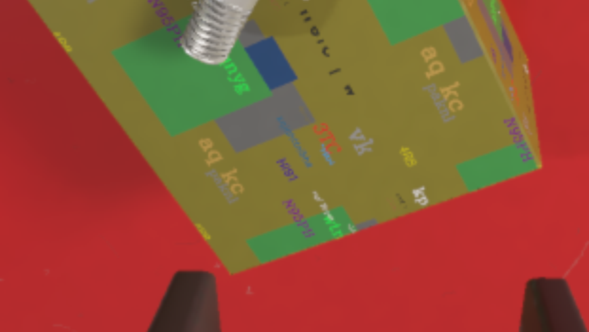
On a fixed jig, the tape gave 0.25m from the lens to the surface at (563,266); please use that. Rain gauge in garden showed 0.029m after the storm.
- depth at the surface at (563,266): 0.25m.
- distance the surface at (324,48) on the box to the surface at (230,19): 0.02m.
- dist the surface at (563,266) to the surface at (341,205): 0.1m.
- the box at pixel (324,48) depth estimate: 0.16m.
